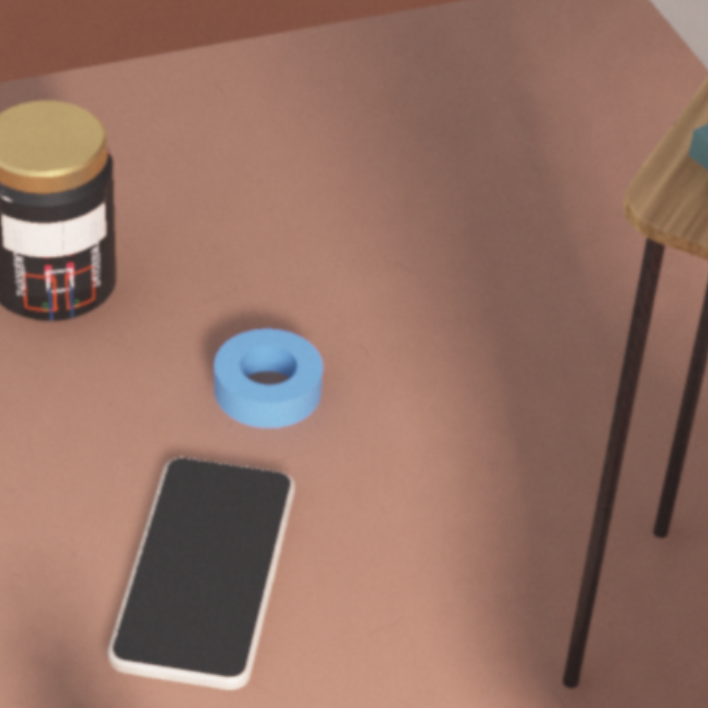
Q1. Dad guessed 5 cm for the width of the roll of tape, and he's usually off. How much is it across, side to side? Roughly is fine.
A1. around 6 cm

